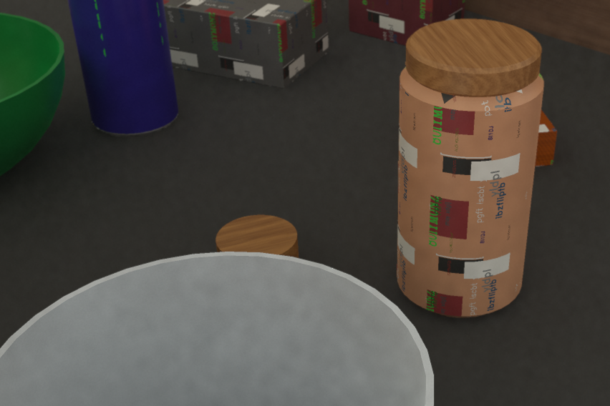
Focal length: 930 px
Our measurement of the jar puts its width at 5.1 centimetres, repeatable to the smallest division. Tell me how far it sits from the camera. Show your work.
Real size ≈ 5.1 cm (from the question)
Endpoints: (399, 167), (534, 169)
Size in the image = sqrt((534 - 399)^2 + (169 - 167)^2) = 135 px
Distance = focal length * real size / size in the image = 930 * 5.1 / 135 = 35.1 cm
